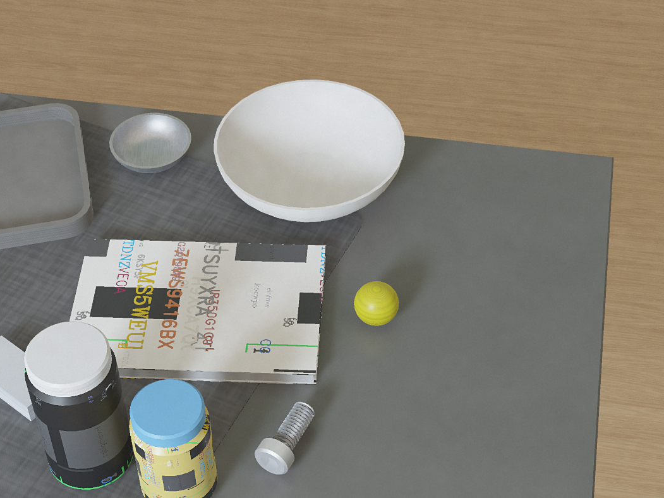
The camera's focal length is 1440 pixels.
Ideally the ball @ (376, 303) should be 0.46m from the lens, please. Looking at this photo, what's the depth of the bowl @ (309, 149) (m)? around 1.444 m
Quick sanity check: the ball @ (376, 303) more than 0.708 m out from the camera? yes
